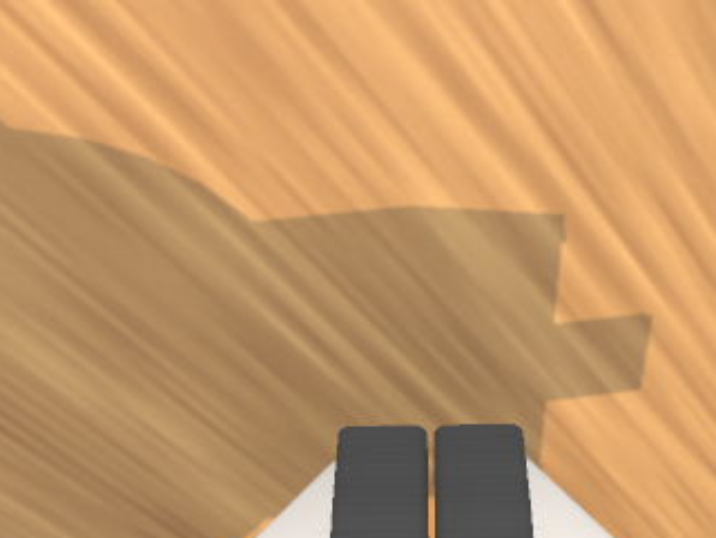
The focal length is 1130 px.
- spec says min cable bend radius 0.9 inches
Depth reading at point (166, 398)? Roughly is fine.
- Its depth is about 5 inches.
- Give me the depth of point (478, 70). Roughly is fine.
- Looks like 4 inches.
